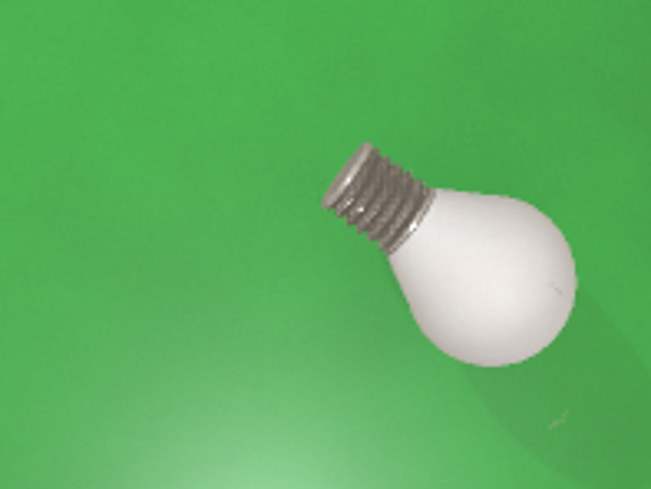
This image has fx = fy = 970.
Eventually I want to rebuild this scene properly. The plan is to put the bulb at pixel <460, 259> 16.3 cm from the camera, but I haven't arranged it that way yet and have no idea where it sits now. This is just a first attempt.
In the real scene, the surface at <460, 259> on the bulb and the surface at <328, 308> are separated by 2.8 cm, point to point.
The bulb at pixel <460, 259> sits 13 cm from the camera.
